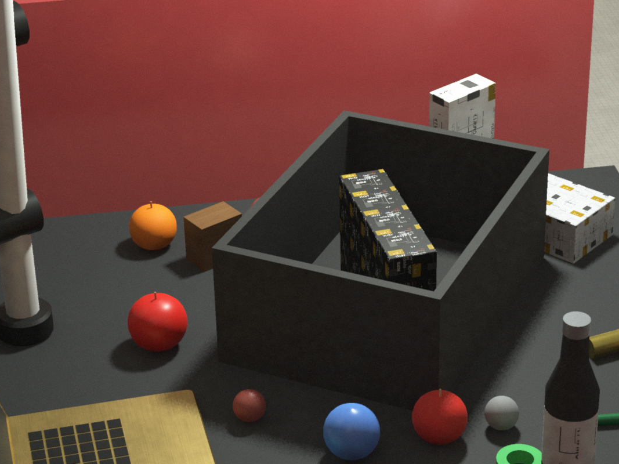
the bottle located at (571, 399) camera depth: 2 metres.
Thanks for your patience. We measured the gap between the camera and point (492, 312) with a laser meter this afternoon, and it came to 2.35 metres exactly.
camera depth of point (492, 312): 2.35 metres.
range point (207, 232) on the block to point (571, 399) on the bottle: 0.67 metres.
